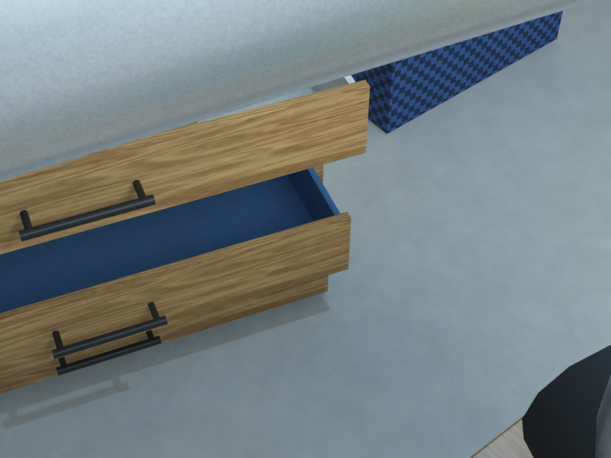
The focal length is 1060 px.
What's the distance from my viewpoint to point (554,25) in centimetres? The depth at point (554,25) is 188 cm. 188
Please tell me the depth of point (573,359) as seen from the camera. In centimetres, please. 143.5
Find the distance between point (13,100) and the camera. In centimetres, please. 20.2
